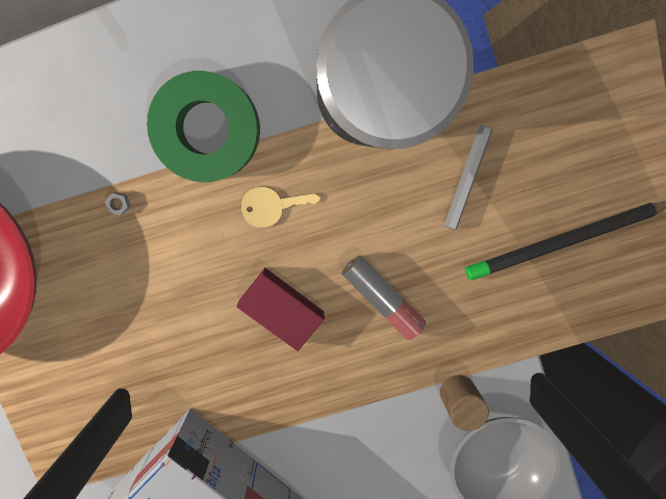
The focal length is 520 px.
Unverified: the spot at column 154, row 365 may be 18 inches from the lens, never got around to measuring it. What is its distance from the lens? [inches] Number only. 14.5
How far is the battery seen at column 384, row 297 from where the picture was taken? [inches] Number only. 13.5
